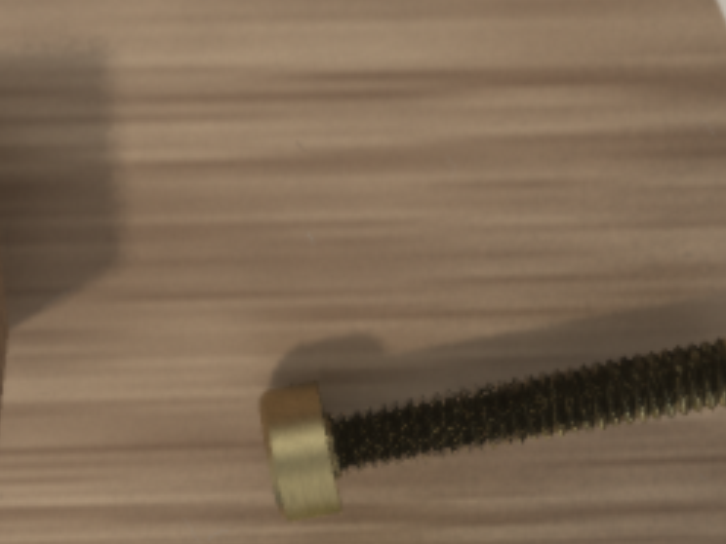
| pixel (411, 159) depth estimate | 22.6 centimetres |
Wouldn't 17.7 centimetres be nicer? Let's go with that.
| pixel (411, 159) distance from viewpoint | 22.6 centimetres |
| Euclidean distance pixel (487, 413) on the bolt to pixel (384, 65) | 5.2 centimetres |
